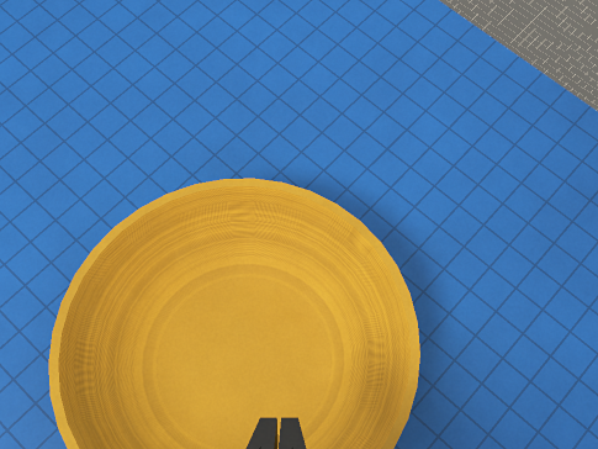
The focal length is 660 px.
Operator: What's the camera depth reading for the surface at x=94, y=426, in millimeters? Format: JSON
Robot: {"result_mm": 208}
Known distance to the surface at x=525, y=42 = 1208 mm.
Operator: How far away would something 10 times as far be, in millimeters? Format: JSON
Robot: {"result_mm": 12080}
